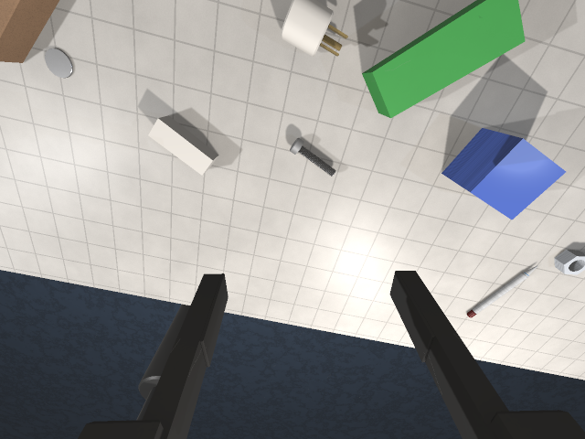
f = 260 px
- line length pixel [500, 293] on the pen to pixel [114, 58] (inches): 19.4
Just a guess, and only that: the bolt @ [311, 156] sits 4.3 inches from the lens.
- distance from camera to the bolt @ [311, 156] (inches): 10
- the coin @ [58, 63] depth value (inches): 9.1
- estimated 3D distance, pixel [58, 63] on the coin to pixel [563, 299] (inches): 24.5
